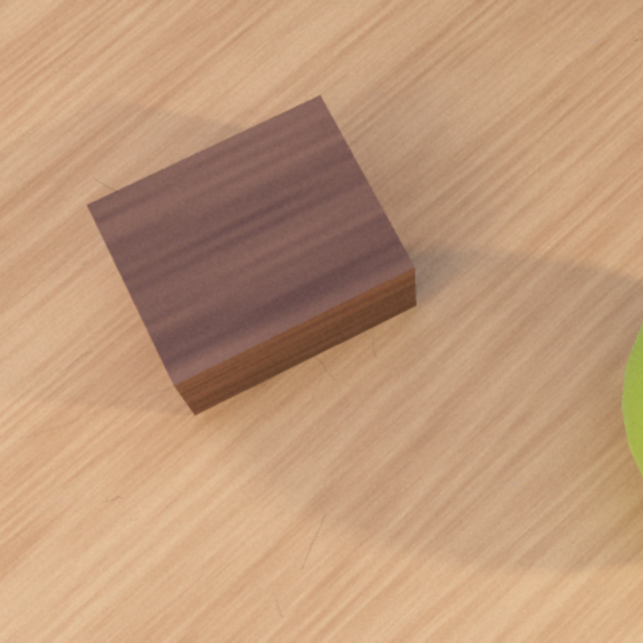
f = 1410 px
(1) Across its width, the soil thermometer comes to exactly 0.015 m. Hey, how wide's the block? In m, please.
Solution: About 0.06 m.
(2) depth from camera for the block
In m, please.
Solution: I'd estimate 0.31 m.
